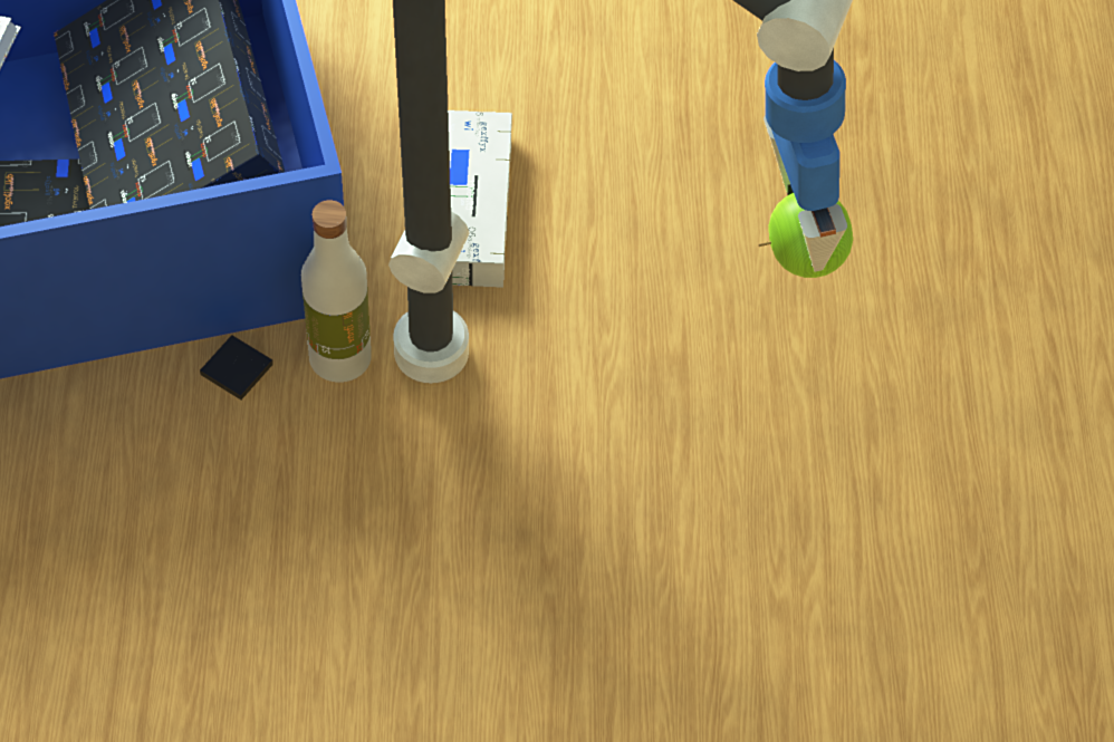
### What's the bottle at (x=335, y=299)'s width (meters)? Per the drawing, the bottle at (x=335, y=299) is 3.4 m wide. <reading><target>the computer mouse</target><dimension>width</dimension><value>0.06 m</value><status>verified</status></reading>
3.4 m can't be right. It looks like about 0.06 m.

